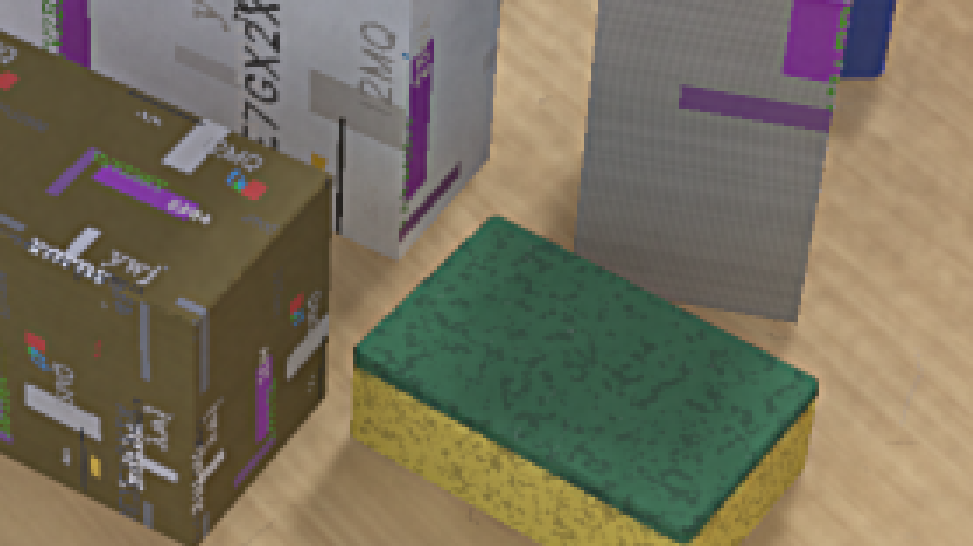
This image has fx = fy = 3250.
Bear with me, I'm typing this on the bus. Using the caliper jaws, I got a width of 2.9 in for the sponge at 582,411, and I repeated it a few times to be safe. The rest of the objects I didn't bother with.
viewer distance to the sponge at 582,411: 33.4 in
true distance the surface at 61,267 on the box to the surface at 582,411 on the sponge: 5.6 in
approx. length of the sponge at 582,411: 4.4 in
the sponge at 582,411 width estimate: 2.9 in
